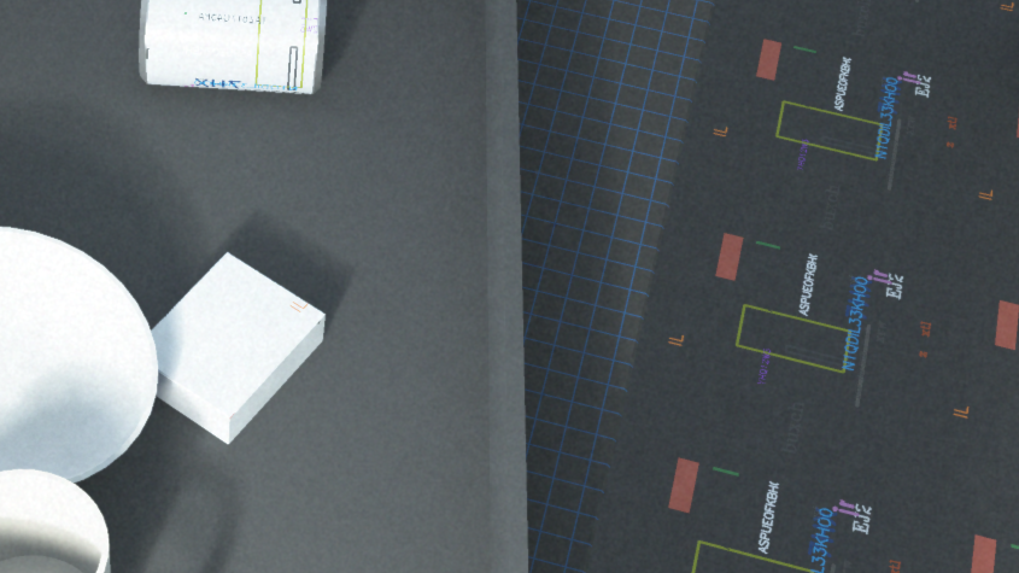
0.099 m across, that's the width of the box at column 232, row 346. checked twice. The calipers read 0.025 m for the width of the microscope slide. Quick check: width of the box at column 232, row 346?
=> 0.099 m
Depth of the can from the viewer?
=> approx. 1.331 m
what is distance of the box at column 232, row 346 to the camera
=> approx. 1.238 m
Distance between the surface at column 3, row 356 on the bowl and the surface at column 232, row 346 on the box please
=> approx. 0.135 m
